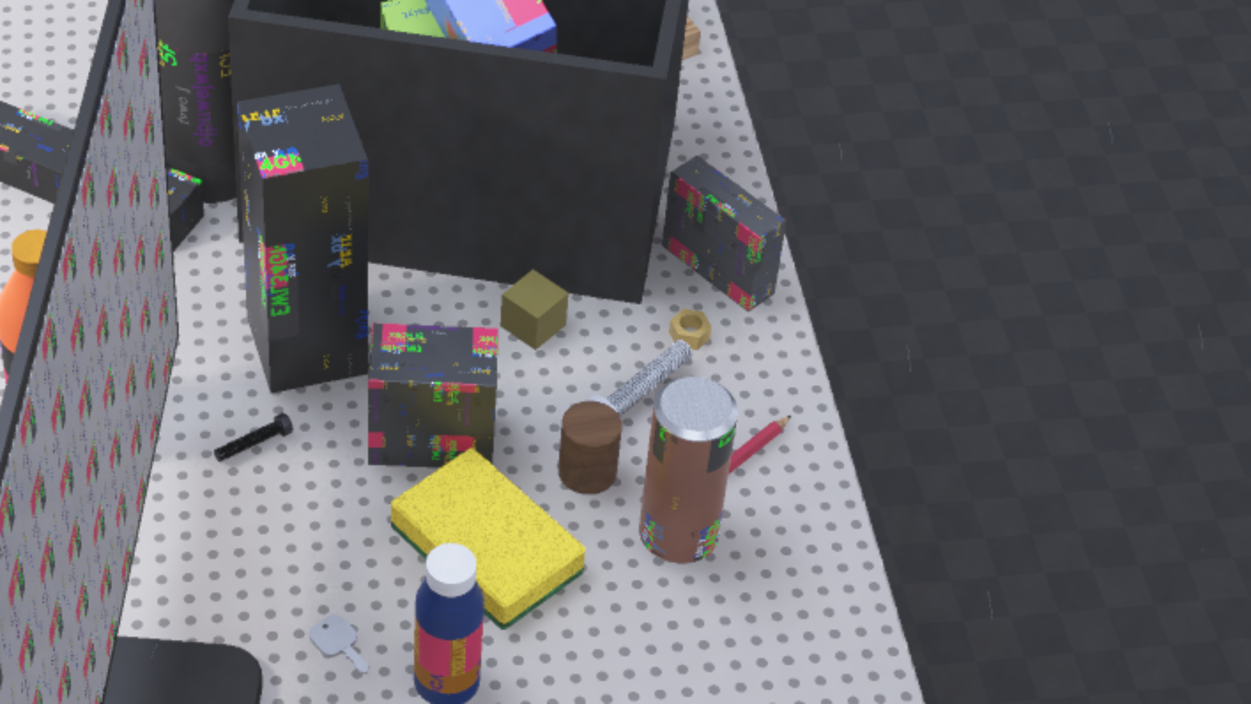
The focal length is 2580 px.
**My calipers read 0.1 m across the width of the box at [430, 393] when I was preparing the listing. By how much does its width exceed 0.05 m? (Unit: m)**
0.05

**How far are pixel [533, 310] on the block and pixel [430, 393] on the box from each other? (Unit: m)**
0.17

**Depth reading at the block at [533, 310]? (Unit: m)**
2.16

